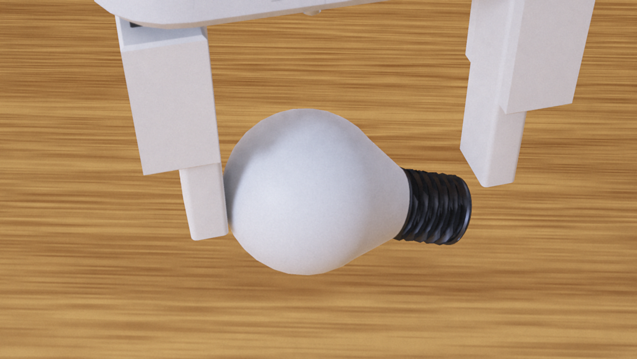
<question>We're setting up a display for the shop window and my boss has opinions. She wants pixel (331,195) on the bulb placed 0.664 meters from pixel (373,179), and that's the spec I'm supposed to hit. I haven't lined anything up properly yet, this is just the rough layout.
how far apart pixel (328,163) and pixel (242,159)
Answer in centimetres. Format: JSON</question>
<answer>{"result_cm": 2.8}</answer>
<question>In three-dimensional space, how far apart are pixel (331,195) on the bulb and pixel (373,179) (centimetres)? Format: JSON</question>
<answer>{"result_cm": 1.7}</answer>
